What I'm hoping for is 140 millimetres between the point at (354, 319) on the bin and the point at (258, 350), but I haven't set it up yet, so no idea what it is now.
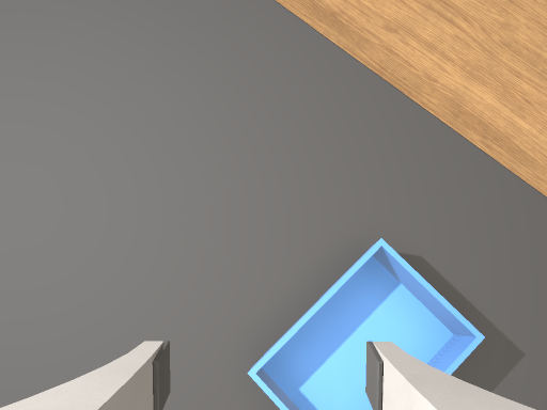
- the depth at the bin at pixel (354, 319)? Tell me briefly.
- Depth: 508 millimetres.
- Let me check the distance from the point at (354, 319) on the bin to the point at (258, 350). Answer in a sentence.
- The distance is about 102 millimetres.
